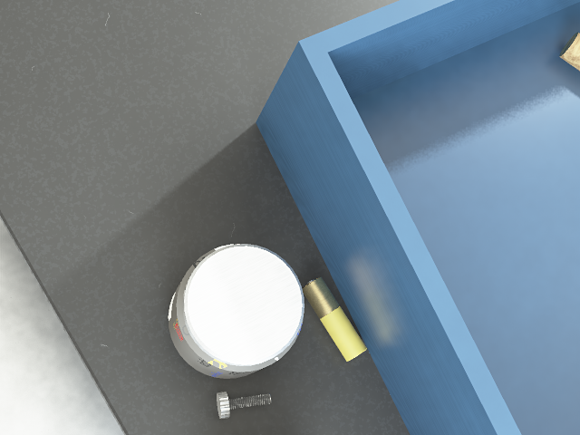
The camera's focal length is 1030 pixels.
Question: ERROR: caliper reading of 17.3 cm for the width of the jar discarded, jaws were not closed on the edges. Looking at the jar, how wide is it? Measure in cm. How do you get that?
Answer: Depth ≈ 69.5 cm
Edges: (180, 283), (294, 340)
Size in pixels = √((294 - 180)² + (340 - 283)²) = 127 px
True size = depth × size in pixels / focal length = 69.5 × 127 / 1030 = 8.6 cm
